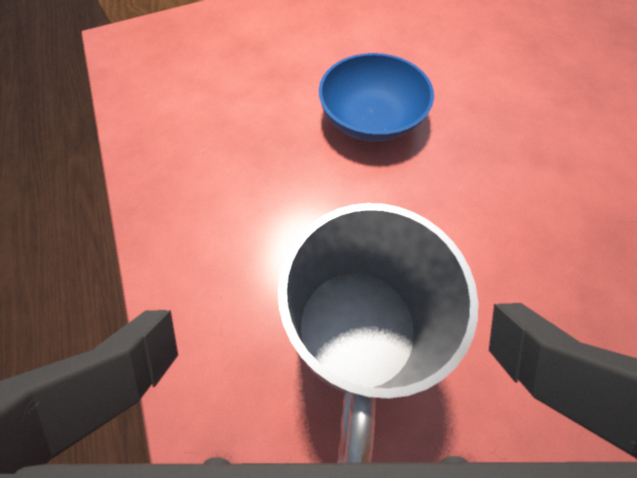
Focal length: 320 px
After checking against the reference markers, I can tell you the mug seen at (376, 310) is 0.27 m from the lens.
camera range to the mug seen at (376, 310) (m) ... 0.27
